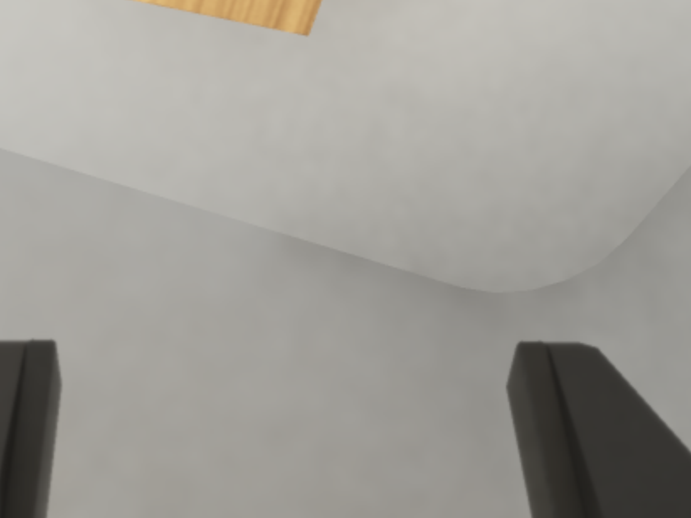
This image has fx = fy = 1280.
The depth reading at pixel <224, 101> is 9 in.
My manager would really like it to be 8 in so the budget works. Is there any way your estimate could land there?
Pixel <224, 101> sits 9 in from the camera.
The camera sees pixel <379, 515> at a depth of 9 in.
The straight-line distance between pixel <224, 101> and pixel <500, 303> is 3 in.
